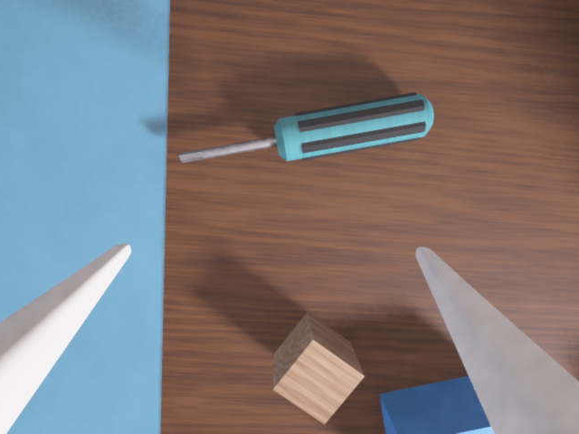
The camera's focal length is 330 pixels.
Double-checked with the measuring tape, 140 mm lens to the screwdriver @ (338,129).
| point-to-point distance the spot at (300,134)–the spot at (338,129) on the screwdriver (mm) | 16 |
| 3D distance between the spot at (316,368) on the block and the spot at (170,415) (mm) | 93 |
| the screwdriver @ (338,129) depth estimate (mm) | 140 |
